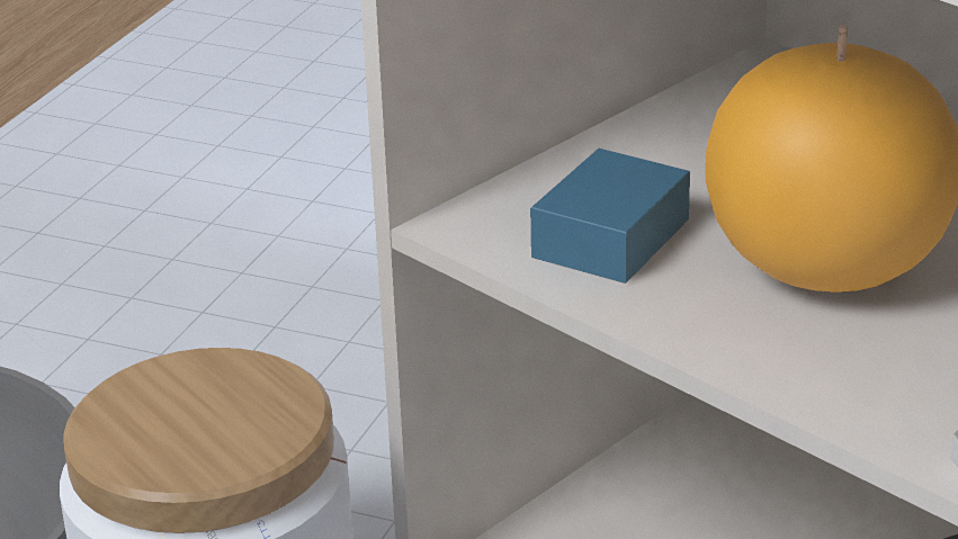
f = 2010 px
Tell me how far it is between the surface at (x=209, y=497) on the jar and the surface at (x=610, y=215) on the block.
About 5.7 in
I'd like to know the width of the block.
About 1.7 in
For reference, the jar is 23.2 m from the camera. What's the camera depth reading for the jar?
Roughly 23.2 in. The 23.2 m figure must have the wrong number or unit.
